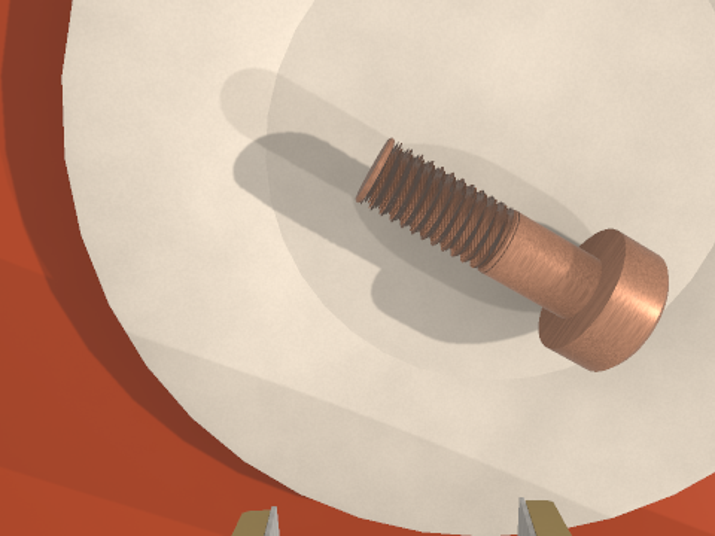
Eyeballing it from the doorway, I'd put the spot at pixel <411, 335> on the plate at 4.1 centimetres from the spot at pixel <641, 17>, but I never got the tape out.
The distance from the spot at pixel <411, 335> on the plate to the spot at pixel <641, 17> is 11.3 centimetres.
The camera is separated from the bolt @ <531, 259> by 16.3 centimetres.
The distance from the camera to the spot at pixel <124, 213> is 18.4 centimetres.
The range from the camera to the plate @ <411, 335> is 20.1 centimetres.
